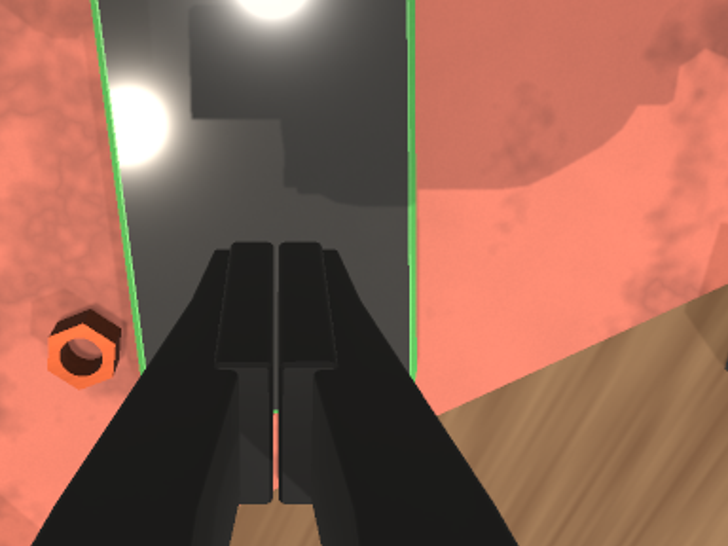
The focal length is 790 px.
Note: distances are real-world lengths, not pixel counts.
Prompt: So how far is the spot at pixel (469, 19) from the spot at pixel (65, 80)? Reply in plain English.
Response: In the real scene, the spot at pixel (469, 19) and the spot at pixel (65, 80) are separated by 9.2 cm, point to point.

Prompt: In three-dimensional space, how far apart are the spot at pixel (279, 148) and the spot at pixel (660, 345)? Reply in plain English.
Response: The Euclidean distance from the spot at pixel (279, 148) to the spot at pixel (660, 345) measures 11.5 cm.

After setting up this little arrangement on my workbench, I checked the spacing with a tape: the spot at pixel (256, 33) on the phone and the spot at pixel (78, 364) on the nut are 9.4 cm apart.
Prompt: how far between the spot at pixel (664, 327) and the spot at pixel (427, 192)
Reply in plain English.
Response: The direct distance between the spot at pixel (664, 327) and the spot at pixel (427, 192) works out to 7.4 cm.

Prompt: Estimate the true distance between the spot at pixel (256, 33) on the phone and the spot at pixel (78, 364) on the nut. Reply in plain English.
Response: A straight line from the spot at pixel (256, 33) on the phone to the spot at pixel (78, 364) on the nut would be 9.4 cm long.

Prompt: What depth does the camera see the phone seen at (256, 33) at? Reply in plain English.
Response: The phone seen at (256, 33) has a depth from the camera of 16.3 cm.

